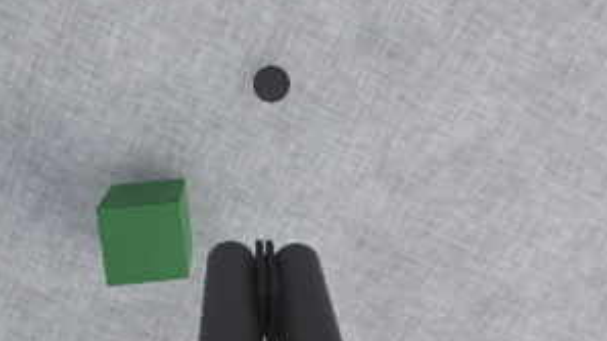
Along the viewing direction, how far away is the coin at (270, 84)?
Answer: about 25.8 centimeters
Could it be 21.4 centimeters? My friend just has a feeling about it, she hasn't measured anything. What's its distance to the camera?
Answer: about 25.8 centimeters
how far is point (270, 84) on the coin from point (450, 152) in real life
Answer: about 10.2 centimeters
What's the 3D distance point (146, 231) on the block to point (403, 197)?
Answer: about 13.6 centimeters
